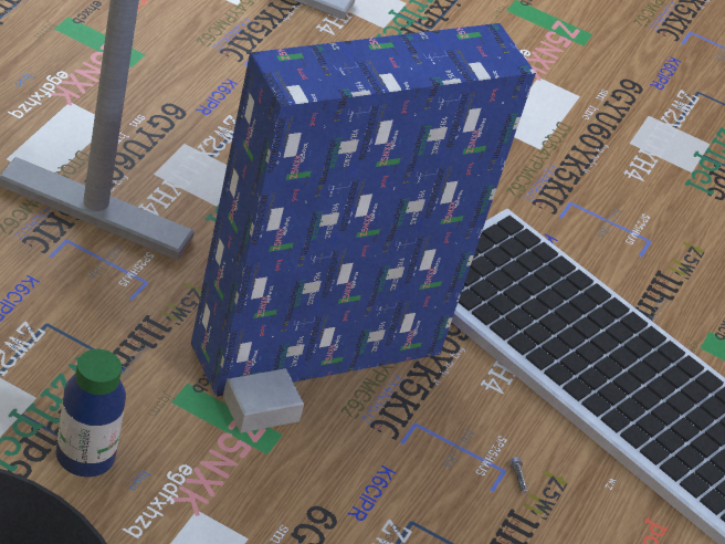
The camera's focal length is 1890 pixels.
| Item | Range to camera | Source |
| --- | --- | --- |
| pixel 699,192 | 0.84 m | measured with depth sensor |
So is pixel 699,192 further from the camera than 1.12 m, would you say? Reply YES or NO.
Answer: NO
